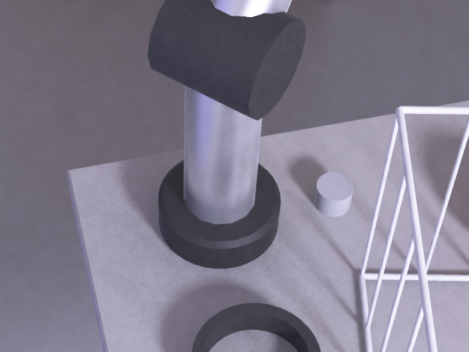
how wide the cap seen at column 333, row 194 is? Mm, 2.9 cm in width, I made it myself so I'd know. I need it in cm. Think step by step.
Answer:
True span ~ 2.9 cm (as stated)
Answer: 2.9 cm
